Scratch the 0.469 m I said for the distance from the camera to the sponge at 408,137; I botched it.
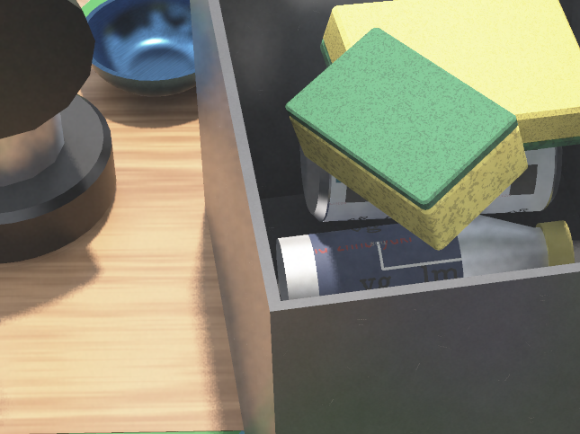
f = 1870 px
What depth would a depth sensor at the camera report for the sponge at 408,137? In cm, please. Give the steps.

True size: about 9.2 cm
Edge pixels: (322, 72), (496, 197)
Size in the image = sqrt((496 - 322)^2 + (197 - 72)^2) = 214 px
Distance = focal length * true size / size in the image = 1870 * 9.2 / 214 = 80.4 cm
